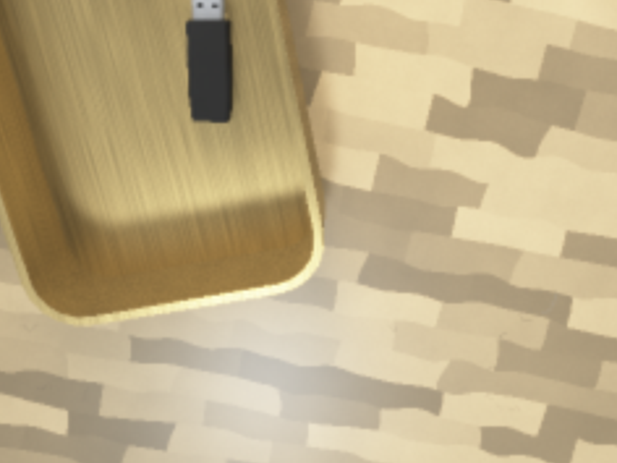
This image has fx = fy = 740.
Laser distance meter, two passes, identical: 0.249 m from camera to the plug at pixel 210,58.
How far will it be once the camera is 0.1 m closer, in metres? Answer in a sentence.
It works out to 0.149 m.
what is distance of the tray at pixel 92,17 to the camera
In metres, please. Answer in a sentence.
That's 0.256 m.
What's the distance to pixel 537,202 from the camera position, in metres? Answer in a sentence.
It's 0.277 m away.
